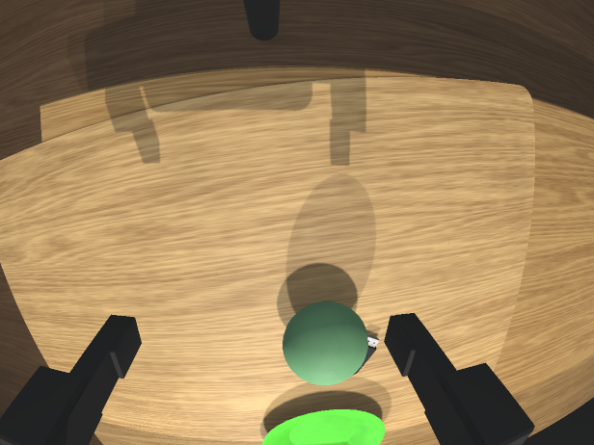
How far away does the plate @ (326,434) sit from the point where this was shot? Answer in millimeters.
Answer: Around 300 mm.
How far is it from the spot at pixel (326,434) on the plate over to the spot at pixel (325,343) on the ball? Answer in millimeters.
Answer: Around 209 mm.
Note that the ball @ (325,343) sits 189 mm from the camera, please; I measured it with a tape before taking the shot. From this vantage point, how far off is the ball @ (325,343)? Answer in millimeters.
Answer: 189 mm.
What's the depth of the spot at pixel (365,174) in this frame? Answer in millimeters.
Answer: Around 219 mm.
